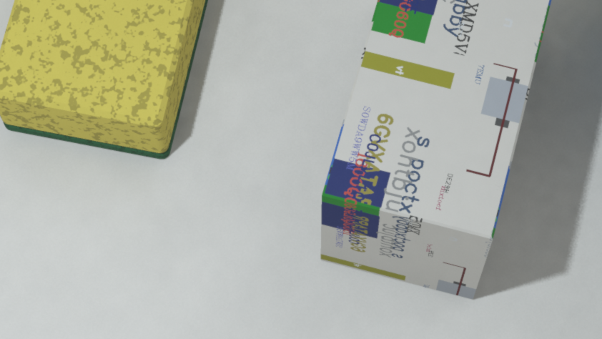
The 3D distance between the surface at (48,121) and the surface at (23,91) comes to 2 cm.
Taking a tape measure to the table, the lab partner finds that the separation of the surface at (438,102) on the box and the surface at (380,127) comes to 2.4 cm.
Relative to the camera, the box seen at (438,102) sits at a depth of 61 cm.
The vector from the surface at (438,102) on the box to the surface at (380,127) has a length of 2.4 cm.
